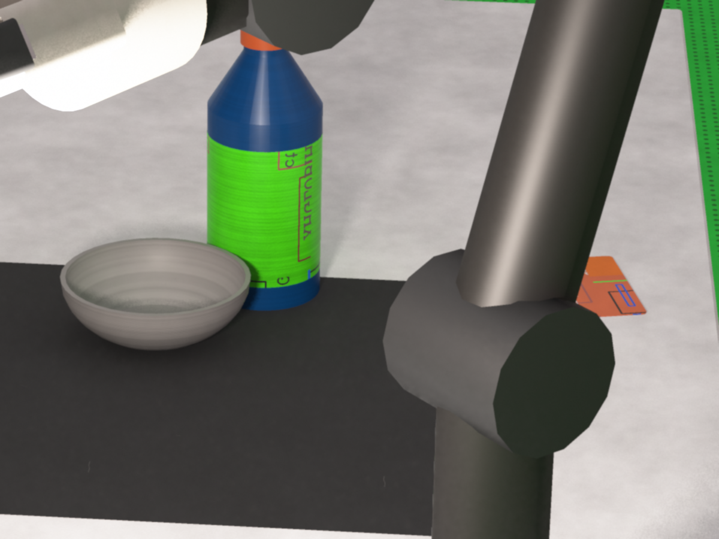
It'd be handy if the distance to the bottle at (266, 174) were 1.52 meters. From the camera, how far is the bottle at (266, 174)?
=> The camera is 1.78 meters from the bottle at (266, 174).
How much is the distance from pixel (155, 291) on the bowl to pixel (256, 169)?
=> roughly 0.1 meters
